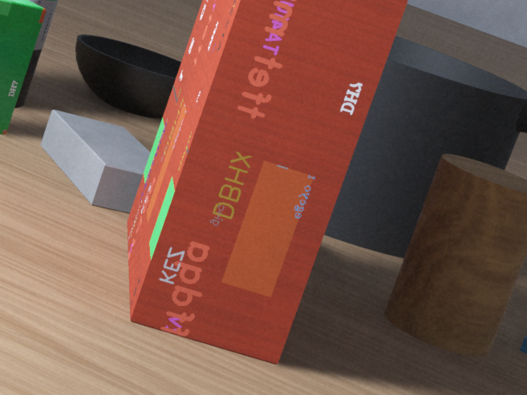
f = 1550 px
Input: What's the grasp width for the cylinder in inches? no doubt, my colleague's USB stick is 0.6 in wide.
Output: Approximately 2.3 in.
